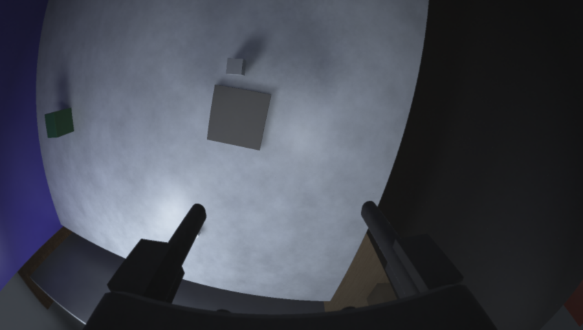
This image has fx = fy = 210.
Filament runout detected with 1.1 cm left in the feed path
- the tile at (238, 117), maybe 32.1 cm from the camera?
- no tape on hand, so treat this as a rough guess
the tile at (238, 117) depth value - 31.3 cm
